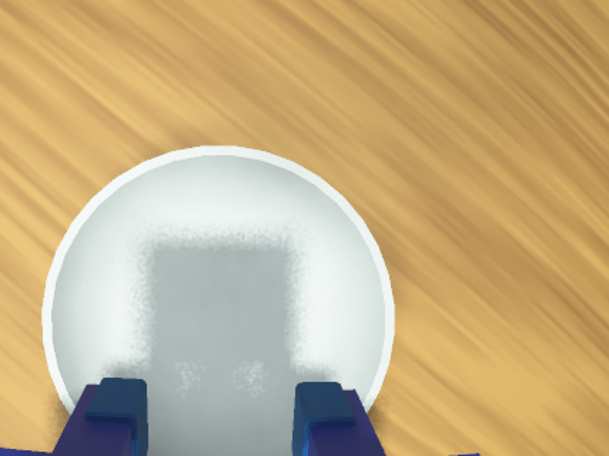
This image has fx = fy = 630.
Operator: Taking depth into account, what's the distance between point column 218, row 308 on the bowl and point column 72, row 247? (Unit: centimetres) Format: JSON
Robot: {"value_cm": 5.4}
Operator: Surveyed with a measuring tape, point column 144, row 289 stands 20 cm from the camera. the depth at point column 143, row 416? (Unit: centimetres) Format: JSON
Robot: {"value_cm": 10}
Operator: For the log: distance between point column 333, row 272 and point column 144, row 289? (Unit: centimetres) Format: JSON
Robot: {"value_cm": 6.2}
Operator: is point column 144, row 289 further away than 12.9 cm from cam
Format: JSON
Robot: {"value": true}
